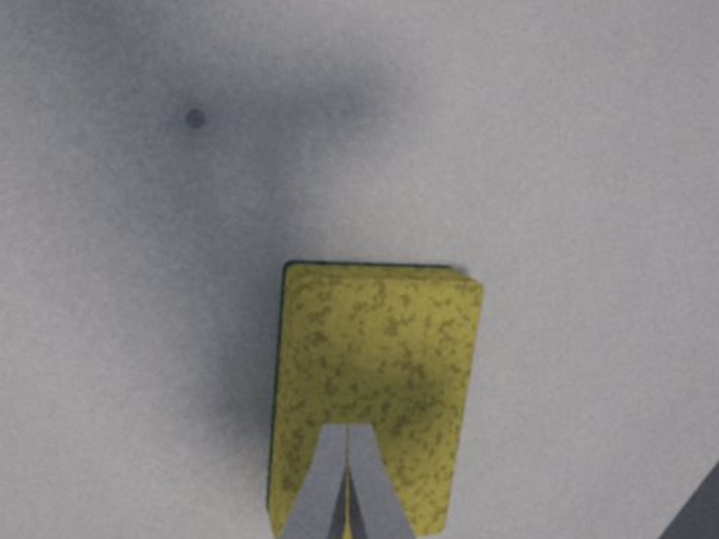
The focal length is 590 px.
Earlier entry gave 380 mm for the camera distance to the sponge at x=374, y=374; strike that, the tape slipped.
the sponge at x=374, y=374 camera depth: 221 mm
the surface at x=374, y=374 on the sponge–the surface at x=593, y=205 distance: 131 mm
